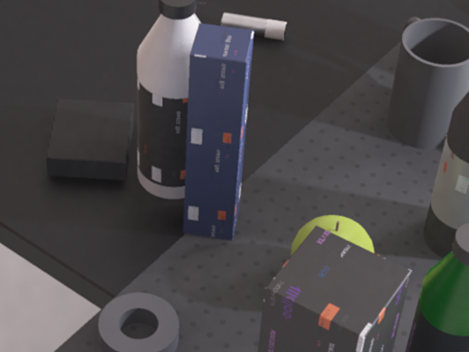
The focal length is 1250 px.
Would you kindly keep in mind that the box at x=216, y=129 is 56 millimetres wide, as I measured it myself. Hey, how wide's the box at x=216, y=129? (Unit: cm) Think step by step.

Real size = 5.6 cm (as stated)
There's nothing to calculate: the width is 5.6 cm.
